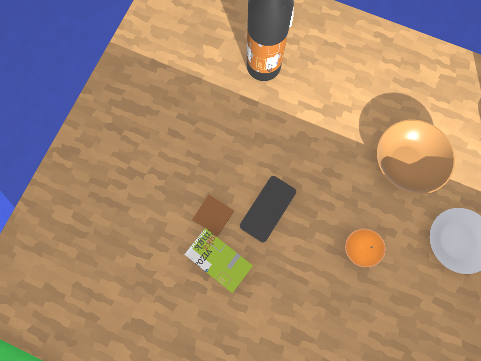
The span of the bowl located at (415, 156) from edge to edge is 175 mm.
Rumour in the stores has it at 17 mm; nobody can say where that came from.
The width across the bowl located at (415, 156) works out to 175 mm.
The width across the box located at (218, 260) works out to 70 mm.
